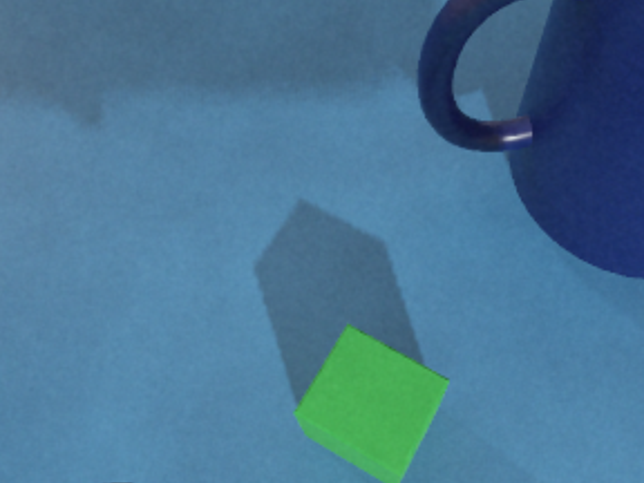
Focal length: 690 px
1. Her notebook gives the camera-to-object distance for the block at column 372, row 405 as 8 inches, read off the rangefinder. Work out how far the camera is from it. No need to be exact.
From what you told me, 8 inches.
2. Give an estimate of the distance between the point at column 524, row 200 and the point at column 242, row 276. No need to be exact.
5 inches
